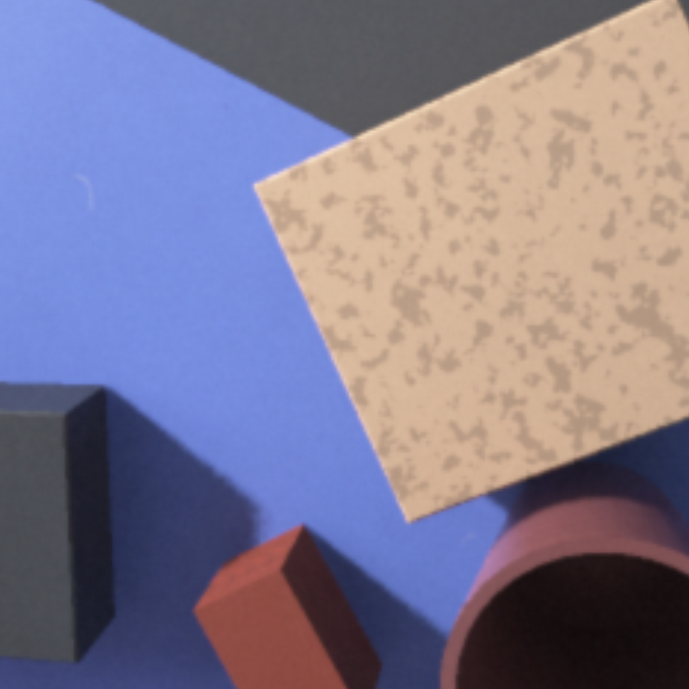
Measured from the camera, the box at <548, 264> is 27 cm away.
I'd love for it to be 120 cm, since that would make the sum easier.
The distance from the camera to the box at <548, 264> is 27 cm.
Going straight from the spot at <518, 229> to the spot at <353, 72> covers 8 cm.
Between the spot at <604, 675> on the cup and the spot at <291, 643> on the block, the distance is 8 cm.
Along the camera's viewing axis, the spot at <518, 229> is 27 cm out.
